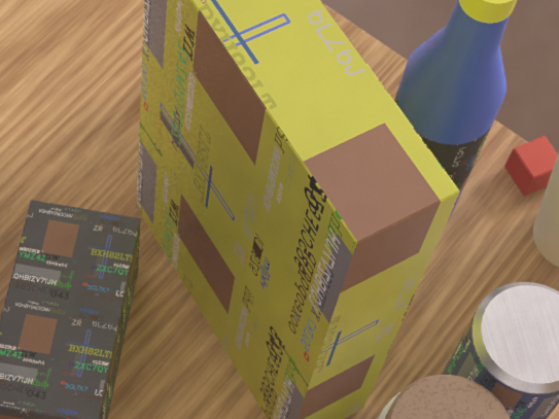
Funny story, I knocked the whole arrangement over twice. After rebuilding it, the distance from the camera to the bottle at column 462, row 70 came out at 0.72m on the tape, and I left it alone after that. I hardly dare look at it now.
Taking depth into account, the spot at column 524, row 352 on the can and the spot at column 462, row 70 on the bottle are 0.145m apart.
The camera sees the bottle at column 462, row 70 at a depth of 0.72m.
